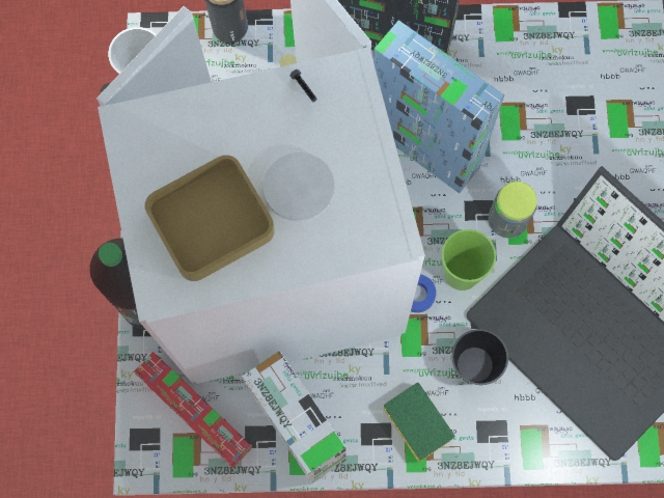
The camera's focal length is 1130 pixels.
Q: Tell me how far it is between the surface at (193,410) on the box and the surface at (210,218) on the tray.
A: approx. 1.6 feet
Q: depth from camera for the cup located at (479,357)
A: approx. 5.9 feet
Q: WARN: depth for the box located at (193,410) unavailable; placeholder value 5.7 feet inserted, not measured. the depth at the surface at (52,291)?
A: approx. 8.6 feet
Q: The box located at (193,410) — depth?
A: approx. 5.8 feet
